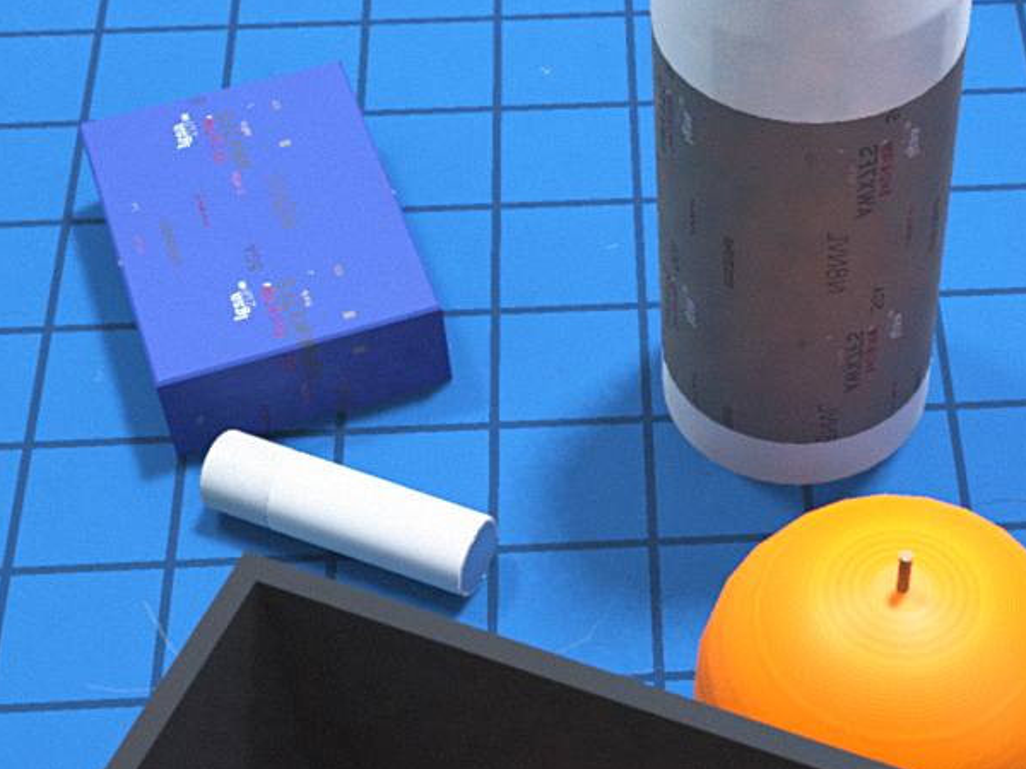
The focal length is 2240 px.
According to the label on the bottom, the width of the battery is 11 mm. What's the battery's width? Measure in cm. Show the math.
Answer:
Real size = 1.1 cm (from the question)
There's nothing to calculate: the width is 1.1 cm.
